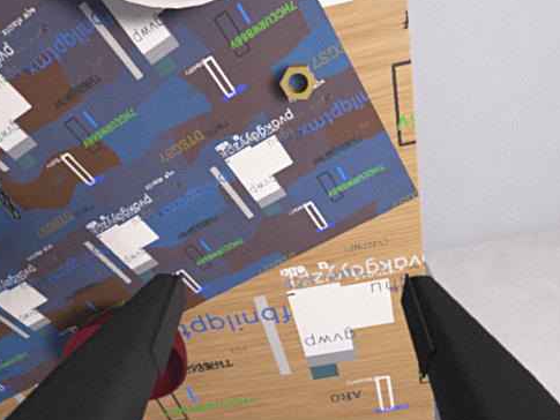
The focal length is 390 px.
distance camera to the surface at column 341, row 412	57.9 cm
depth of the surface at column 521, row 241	136.1 cm
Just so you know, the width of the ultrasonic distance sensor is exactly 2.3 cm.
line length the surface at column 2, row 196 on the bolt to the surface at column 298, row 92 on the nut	29.2 cm
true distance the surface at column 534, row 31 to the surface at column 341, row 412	109.7 cm
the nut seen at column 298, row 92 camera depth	32.2 cm
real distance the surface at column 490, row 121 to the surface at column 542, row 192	35 cm
